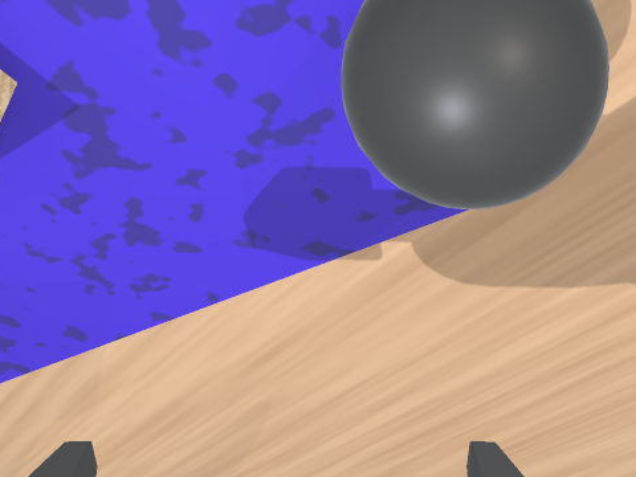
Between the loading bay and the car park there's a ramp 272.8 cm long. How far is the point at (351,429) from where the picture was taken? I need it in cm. 27.9 cm
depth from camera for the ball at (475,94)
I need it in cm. 10.4 cm
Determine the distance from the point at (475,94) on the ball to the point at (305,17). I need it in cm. 4.9 cm
